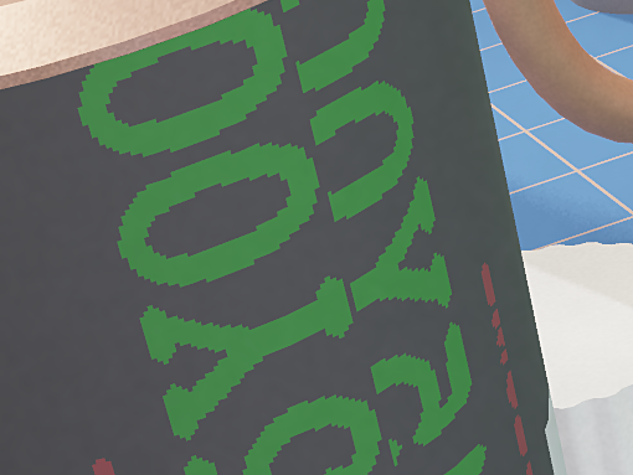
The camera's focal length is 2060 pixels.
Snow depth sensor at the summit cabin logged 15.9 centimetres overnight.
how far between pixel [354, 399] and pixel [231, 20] Straight line: 3.4 centimetres.
